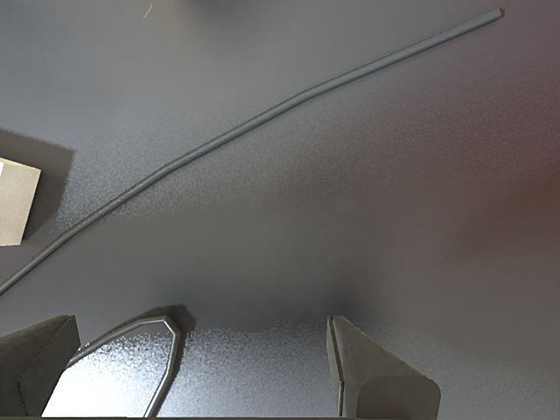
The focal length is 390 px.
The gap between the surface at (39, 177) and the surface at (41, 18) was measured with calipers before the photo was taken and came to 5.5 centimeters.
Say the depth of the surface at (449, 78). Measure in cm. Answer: 11.5
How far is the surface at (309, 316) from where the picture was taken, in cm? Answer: 11.9
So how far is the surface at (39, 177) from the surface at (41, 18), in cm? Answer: 5.5
